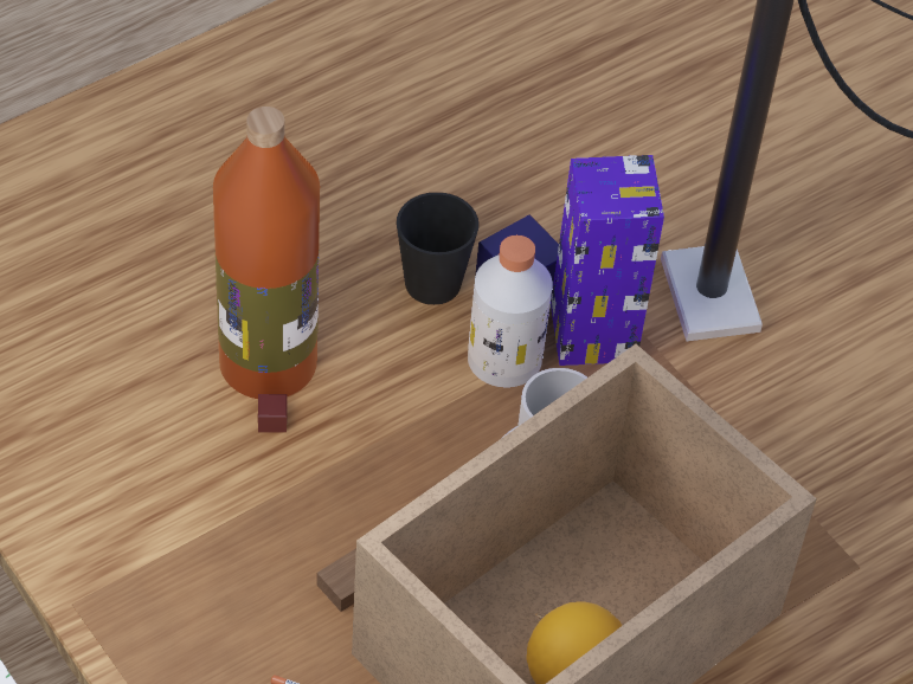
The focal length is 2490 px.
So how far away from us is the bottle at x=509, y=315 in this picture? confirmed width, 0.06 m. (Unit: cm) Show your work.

Real span ≈ 6.0 cm, as given
Endpoints: (473, 307), (547, 315)
Apparent span = sqrt((547 - 473)^2 + (315 - 307)^2) = 74 px
Distance = focal length * real span / apparent span = 2490 * 6.0 / 74 = 201.9 cm
